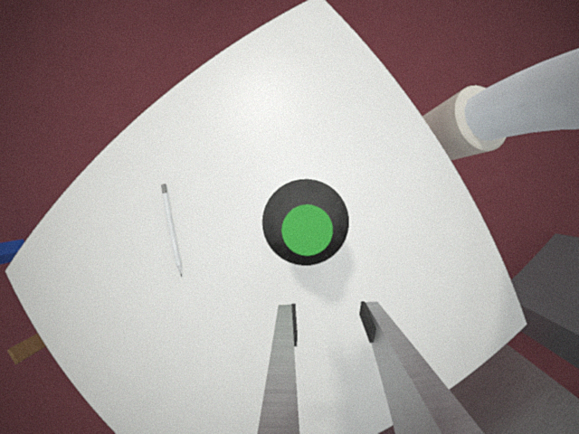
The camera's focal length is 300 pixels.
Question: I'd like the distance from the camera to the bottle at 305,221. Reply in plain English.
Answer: Maybe 0.175 m.

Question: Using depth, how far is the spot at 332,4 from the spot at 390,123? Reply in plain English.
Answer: approx 1.303 m

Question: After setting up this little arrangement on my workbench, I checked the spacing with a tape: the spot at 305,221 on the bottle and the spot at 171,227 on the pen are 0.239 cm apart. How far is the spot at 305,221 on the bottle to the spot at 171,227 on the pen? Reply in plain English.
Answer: I think there's been a mix-up: it looks like 0.239 m, not 0.239 cm.

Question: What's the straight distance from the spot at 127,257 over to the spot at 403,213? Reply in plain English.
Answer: Estimated: 0.368 m.

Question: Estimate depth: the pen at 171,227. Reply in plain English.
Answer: 0.355 m, roughly.

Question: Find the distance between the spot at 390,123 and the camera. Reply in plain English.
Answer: Estimated at 0.343 m.

